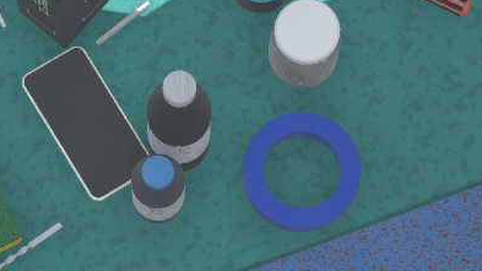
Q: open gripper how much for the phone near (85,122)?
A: 0.07 m
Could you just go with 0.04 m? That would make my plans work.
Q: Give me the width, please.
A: 0.07 m
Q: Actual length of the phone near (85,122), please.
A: 0.14 m
